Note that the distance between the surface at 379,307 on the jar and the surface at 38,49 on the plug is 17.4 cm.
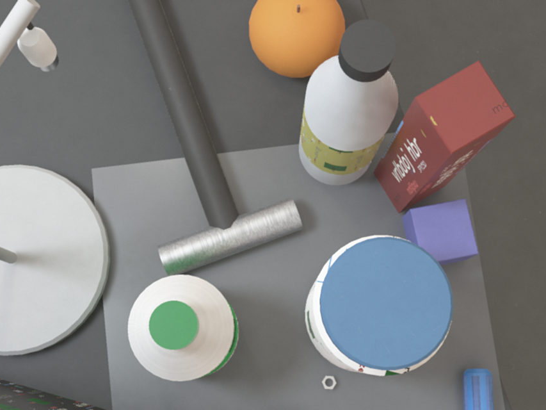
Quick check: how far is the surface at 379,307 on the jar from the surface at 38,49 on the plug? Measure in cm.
It comes to 17.4 cm.
